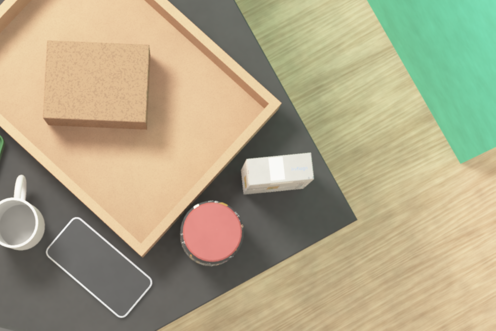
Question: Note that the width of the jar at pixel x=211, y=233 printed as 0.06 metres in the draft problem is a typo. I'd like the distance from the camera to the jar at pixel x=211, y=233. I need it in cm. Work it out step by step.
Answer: True size ≈ 8.9 cm
Edge pixels: (180, 233), (243, 233)
Size in pixels = 243 − 180 = 63 px
Focal length ≈ 1450 px
Depth = focal length × true size / size in pixels = 1450 × 8.9 / 63 = 204.8 cm
